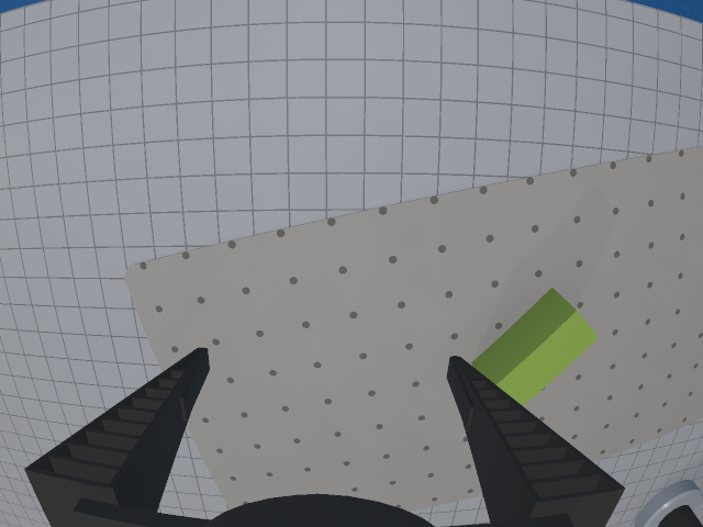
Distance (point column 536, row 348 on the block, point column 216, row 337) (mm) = 215
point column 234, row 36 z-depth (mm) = 252
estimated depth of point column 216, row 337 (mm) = 316
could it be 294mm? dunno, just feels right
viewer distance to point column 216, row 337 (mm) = 316
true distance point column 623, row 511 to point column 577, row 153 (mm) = 397
